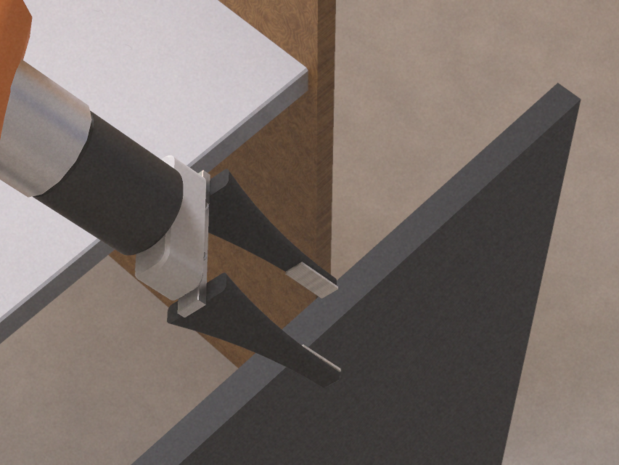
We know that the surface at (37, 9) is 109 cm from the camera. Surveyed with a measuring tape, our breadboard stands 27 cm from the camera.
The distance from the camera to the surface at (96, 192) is 65 cm.
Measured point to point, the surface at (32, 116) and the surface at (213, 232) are 13 cm apart.
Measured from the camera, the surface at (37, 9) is 109 cm away.
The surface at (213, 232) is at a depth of 73 cm.
